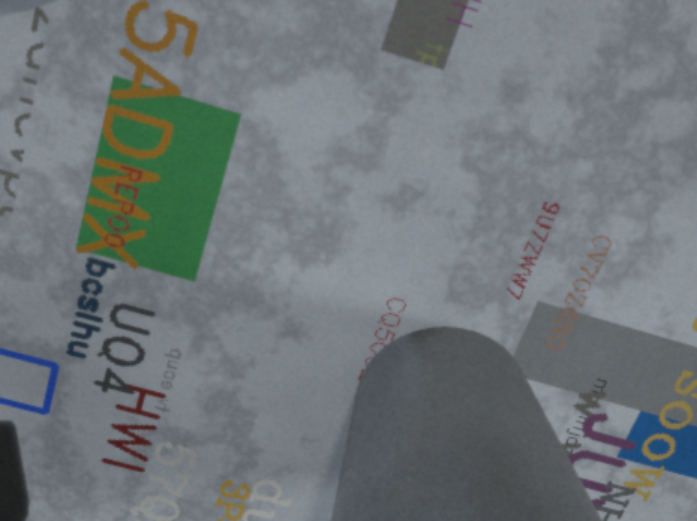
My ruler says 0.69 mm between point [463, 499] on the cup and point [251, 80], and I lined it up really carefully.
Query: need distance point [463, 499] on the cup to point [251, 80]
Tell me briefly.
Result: It looks closer to 119 mm, so I'd double-check that 0.69 mm.
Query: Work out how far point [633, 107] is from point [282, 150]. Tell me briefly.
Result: Somewhere around 95 mm.
